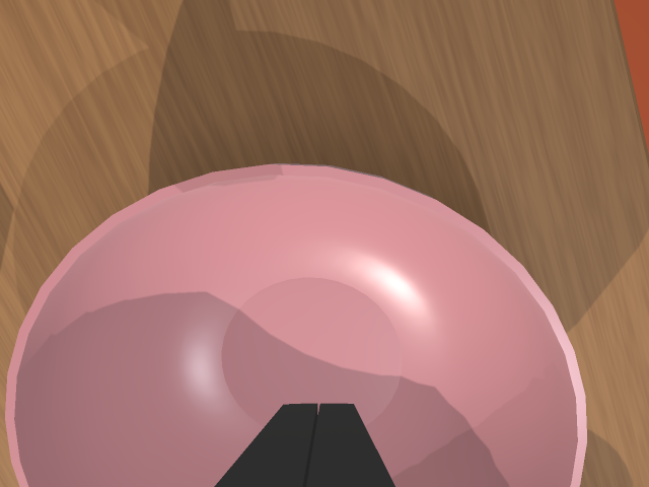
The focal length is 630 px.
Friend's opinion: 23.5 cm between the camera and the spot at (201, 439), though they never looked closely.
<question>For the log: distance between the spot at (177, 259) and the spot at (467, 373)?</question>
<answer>12.1 cm.</answer>
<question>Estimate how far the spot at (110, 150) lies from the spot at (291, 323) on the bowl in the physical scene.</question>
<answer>9.8 cm.</answer>
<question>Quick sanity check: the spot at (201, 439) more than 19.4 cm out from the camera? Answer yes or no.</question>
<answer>Yes.</answer>
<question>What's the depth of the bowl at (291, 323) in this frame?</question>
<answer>25.9 cm.</answer>
